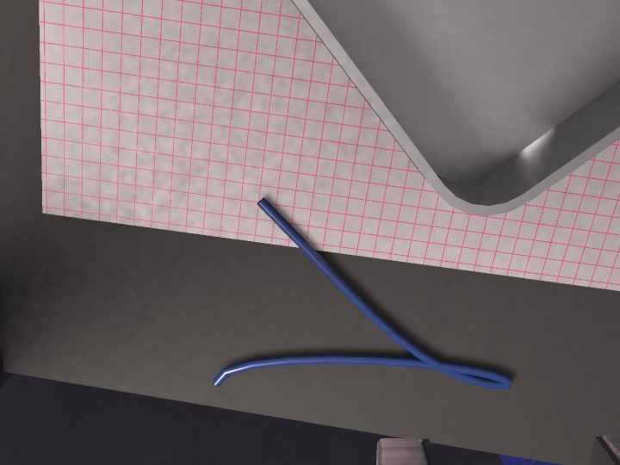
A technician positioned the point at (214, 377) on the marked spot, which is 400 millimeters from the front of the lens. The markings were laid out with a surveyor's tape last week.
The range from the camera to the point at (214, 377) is 400 millimeters.
